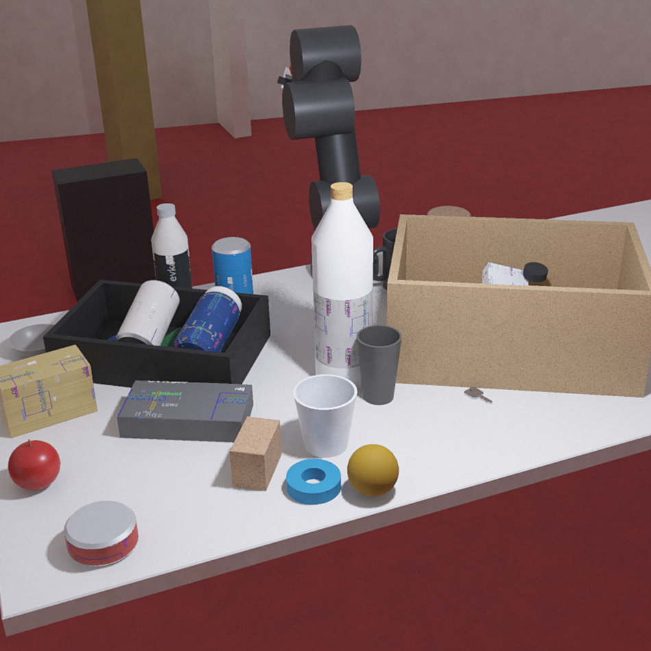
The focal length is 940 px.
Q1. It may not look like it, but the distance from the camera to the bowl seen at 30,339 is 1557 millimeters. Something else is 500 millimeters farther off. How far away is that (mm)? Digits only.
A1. 2057

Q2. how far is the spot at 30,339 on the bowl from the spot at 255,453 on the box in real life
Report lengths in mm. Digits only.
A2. 563

